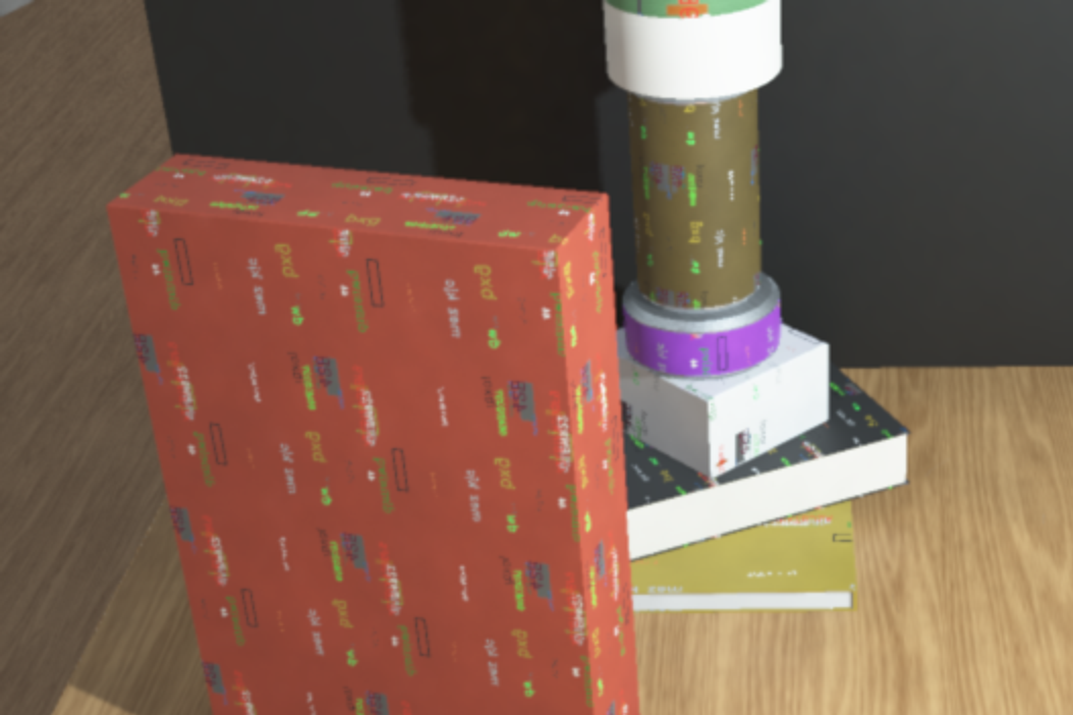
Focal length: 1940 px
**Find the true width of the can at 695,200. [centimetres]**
6.4 centimeters.

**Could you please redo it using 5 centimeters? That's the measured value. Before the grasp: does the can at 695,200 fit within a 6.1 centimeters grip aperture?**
Yes.

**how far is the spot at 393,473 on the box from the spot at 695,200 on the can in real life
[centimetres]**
20.3 centimeters.

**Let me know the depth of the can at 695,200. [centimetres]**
76.8 centimeters.

